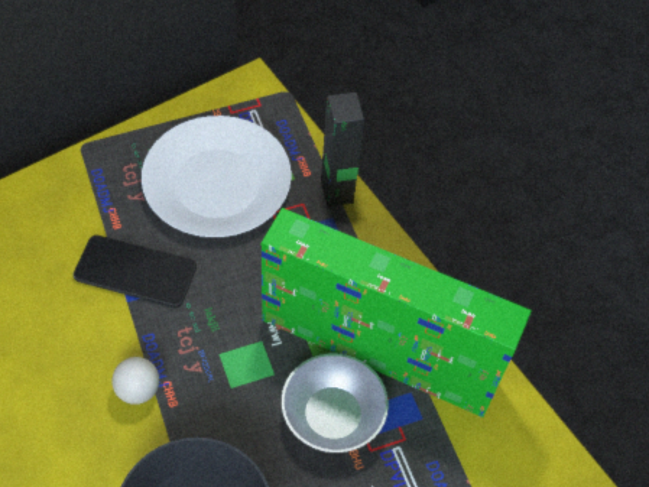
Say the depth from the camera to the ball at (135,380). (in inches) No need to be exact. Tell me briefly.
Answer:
The ball at (135,380) sits about 47 inches away.
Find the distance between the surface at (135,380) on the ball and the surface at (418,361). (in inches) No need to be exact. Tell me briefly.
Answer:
That's roughly 13 inches.
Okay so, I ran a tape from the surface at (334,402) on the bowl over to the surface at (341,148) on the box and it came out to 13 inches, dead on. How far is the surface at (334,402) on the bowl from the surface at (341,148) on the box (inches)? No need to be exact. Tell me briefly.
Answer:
It comes to 13 inches.
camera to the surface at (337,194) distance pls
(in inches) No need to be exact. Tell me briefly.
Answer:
56 inches from the camera.
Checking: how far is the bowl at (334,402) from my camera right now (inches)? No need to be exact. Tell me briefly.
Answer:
The depth is 50 inches.
